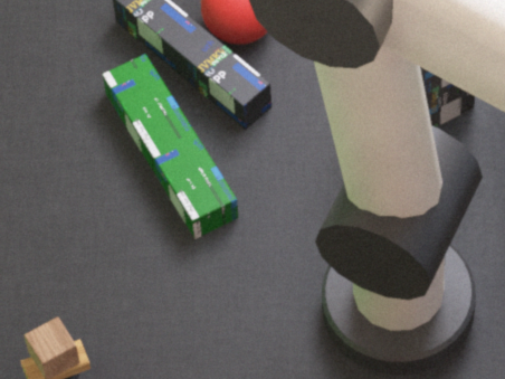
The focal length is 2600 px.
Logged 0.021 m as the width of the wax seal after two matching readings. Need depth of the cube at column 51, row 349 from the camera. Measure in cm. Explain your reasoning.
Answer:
Physical size ≈ 3.9 cm
Edges: (32, 359), (70, 338)
Size in pixels = √((70 - 32)² + (359 - 338)²) = 43 px
Depth = focal length × physical size / size in pixels = 2600 × 3.9 / 43 = 235.8 cm
